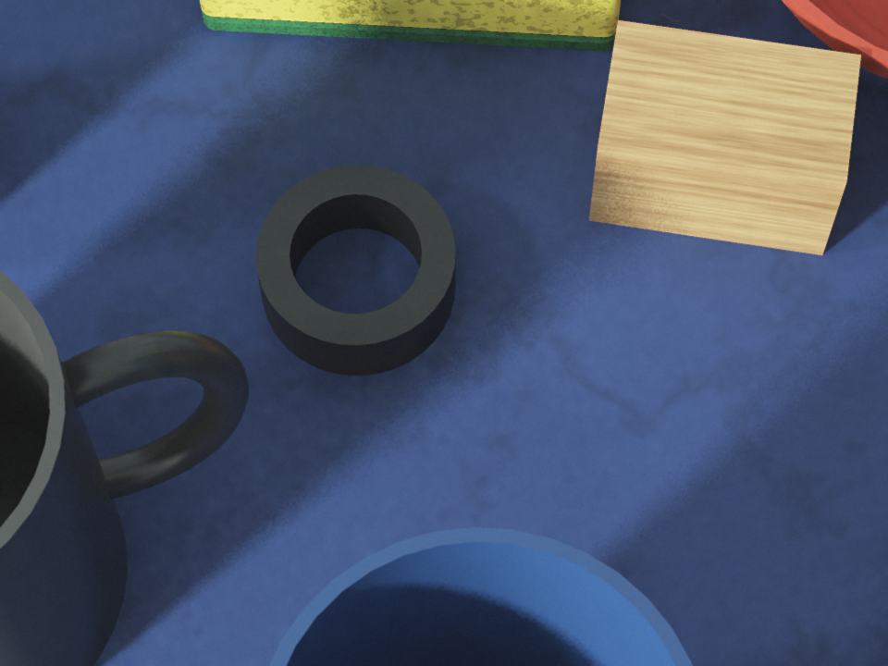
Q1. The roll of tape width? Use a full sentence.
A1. Edge to edge, the roll of tape spans 4.8 centimeters.

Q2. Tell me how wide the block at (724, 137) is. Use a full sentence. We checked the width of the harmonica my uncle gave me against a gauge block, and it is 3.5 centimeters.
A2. In reality, the block at (724, 137) is 5.9 centimeters wide.

